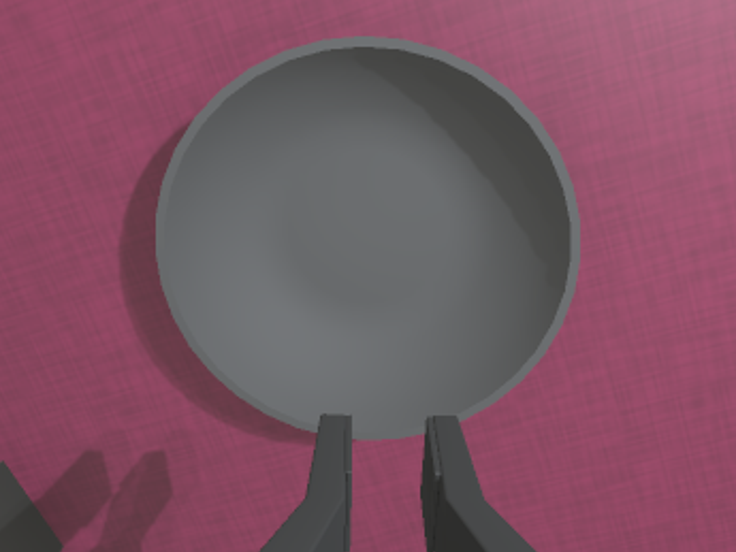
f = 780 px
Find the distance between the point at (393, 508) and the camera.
Approximately 31.7 centimetres
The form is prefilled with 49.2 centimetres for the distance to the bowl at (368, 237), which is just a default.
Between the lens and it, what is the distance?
Approximately 27.3 centimetres
